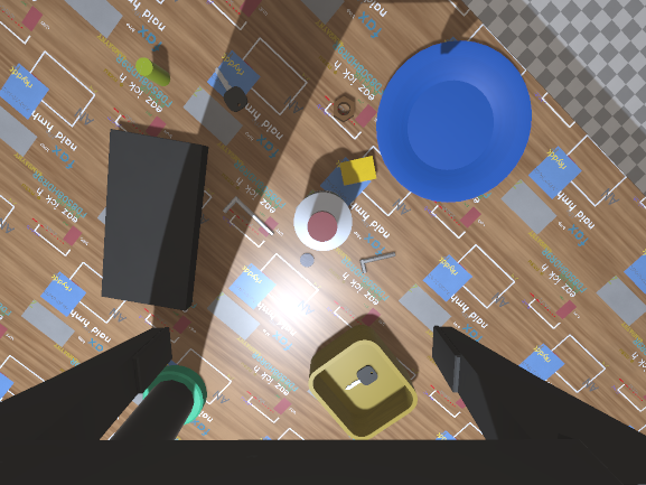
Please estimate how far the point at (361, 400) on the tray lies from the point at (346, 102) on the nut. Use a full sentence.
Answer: Going straight from the point at (361, 400) on the tray to the point at (346, 102) on the nut covers 422 mm.
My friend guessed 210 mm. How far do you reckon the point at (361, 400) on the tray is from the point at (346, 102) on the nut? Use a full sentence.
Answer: The direct distance between the point at (361, 400) on the tray and the point at (346, 102) on the nut works out to 422 mm.
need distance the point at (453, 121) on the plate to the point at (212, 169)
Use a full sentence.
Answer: As the crow flies, the point at (453, 121) on the plate to the point at (212, 169) is 322 mm.
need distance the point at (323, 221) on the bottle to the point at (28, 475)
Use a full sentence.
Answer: The direct distance between the point at (323, 221) on the bottle and the point at (28, 475) works out to 305 mm.
